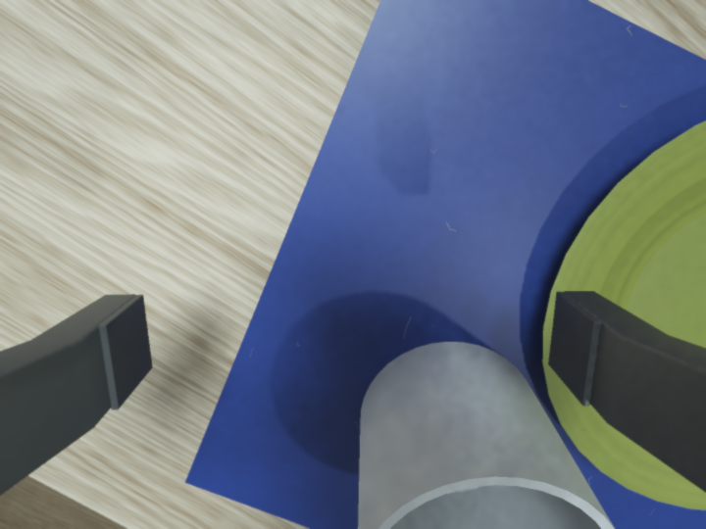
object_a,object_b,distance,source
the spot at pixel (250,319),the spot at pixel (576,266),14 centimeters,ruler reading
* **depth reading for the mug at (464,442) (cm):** 16
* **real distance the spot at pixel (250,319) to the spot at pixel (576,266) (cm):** 14
